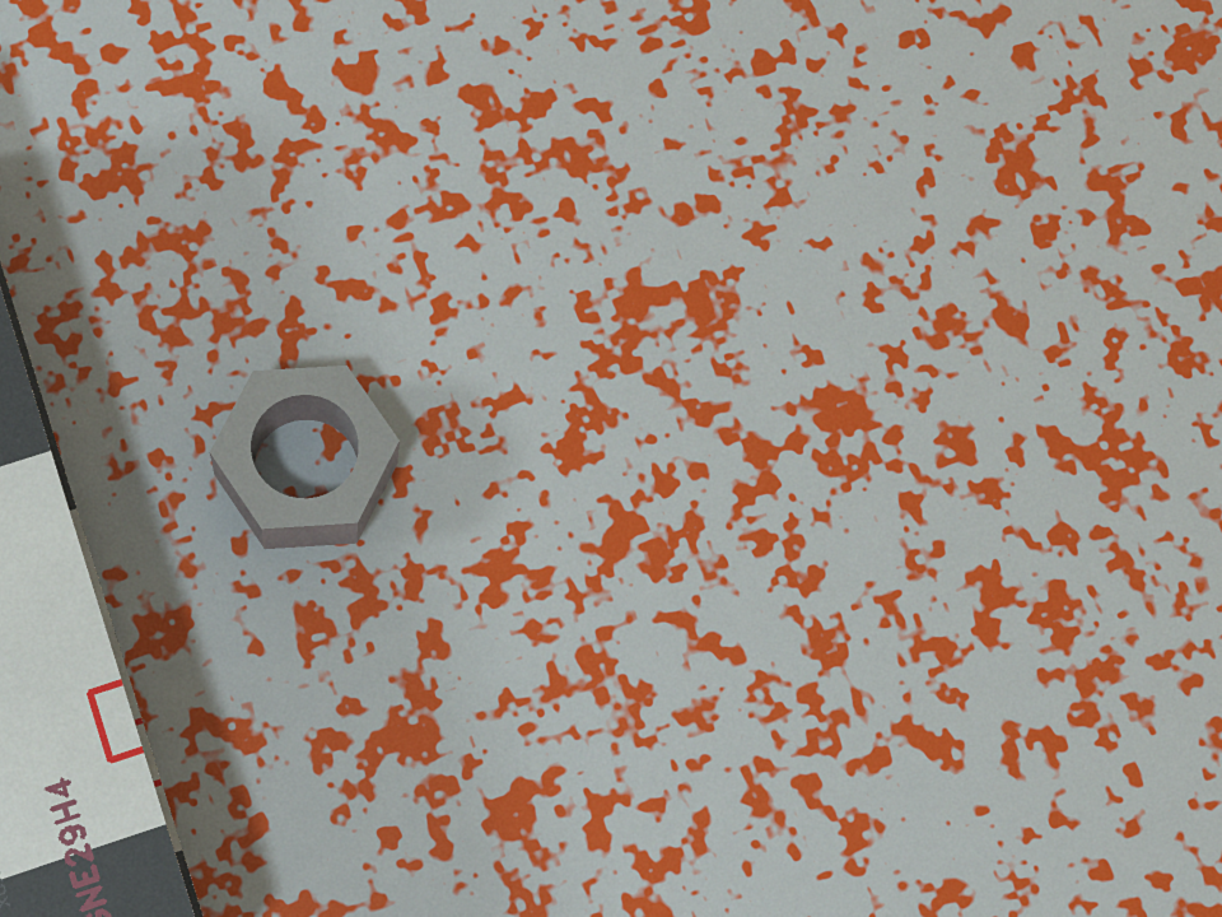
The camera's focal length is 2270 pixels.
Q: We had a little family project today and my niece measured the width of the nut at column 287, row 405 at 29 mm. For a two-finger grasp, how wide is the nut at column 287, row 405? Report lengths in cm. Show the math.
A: Physical size = 2.9 cm (your figure)
Answer: 2.9 cm
